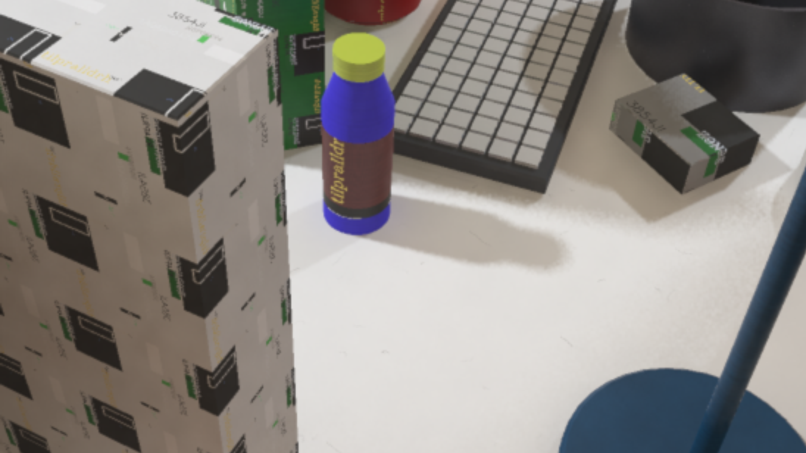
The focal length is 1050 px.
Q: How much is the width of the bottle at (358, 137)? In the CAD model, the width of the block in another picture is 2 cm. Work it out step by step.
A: Distance from the camera ≈ 62.4 cm
Opposite edges: (322, 133), (393, 133)
Size in the image = 393 - 322 = 71 px
Physical size = distance from the camera * size in the image / focal length = 62.4 * 71 / 1050 = 4.2 cm
